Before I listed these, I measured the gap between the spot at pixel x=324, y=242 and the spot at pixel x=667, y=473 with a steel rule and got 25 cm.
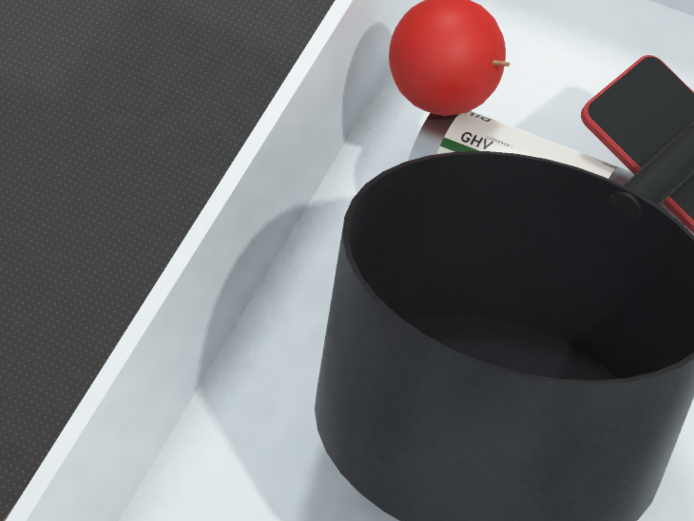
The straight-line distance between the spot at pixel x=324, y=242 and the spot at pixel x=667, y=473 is 25 cm.
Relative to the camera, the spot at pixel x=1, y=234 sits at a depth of 217 cm.
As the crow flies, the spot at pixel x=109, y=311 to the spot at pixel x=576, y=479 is 131 cm.
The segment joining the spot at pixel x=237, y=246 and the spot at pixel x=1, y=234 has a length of 122 cm.
